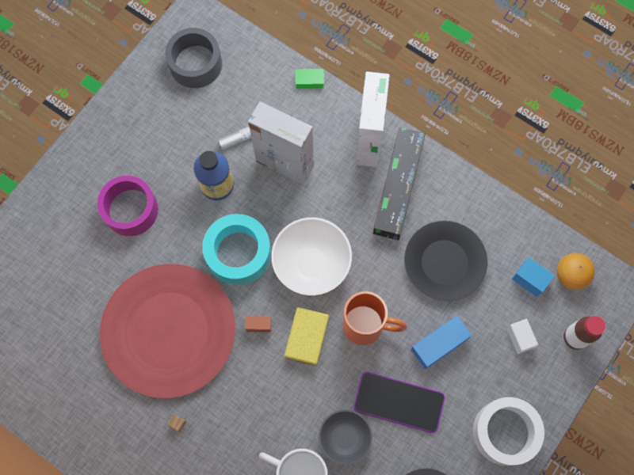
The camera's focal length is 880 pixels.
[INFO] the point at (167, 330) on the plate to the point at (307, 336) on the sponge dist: 24 centimetres
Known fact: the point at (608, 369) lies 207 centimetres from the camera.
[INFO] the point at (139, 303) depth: 150 centimetres
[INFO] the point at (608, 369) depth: 207 centimetres
